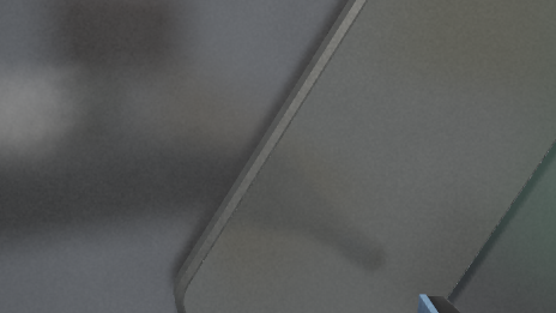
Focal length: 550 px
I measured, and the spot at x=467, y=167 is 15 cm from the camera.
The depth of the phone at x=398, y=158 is 14 cm.
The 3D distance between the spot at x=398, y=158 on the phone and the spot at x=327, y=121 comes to 2 cm.
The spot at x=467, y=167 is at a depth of 15 cm.
